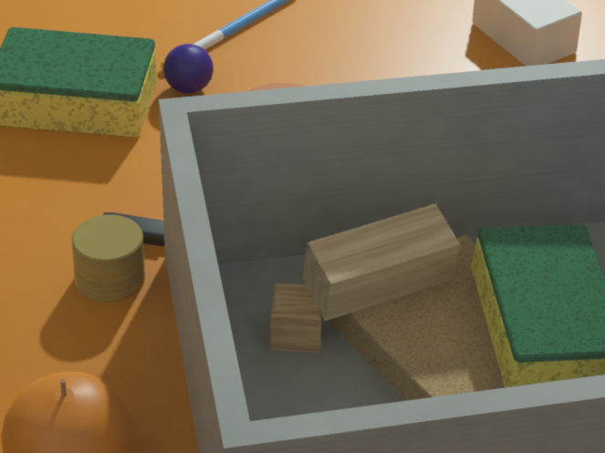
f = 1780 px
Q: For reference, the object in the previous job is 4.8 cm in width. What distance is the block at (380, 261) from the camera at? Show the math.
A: True size: about 4.5 cm
Opposite edges: (369, 224), (393, 298)
Size in pixels = sqrt((393 - 369)^2 + (298 - 224)^2) = 78 px
Distance from the camera = focal length * true size / size in pixels = 1780 * 4.5 / 78 = 102.7 cm
